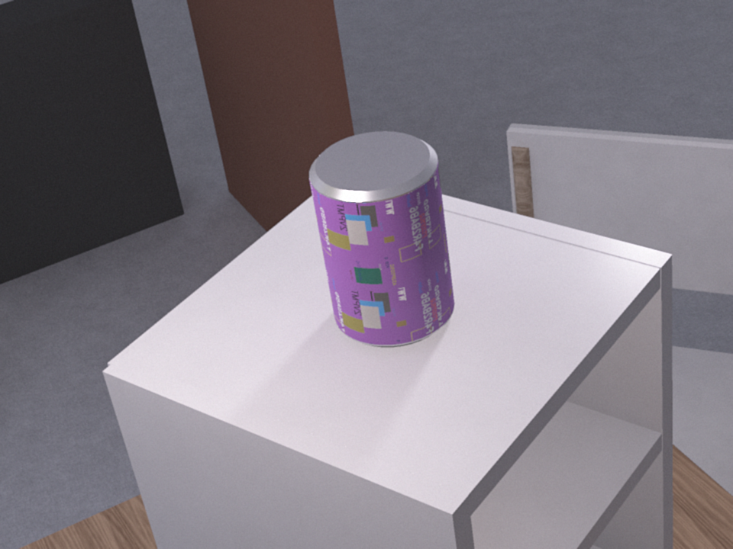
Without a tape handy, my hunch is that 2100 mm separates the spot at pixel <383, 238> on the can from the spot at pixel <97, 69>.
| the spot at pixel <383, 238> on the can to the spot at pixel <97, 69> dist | 2677 mm. |
